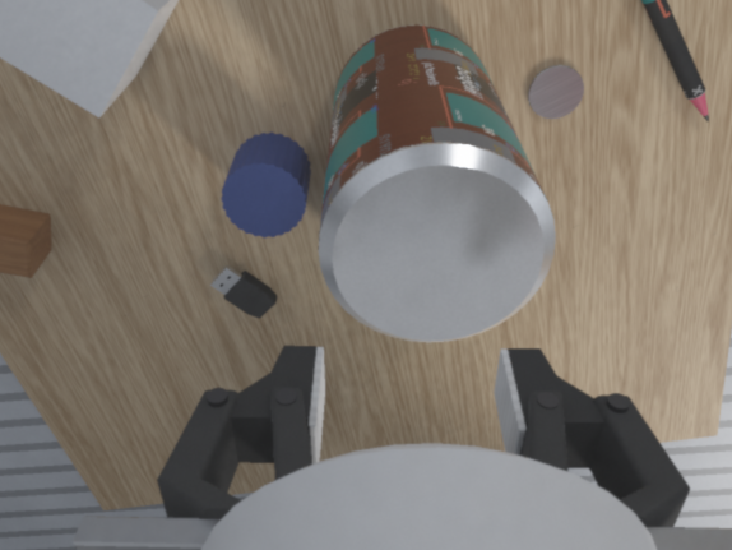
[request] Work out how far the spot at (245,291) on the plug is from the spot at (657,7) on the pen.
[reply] 218 mm.
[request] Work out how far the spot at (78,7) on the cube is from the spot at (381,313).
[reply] 143 mm.
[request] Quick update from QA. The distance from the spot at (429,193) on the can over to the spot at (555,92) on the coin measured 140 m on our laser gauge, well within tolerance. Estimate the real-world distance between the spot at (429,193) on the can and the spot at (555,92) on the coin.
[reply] That 140 m doesn't fit this picture. I'd estimate 137 mm.
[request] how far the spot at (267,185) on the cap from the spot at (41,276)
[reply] 145 mm.
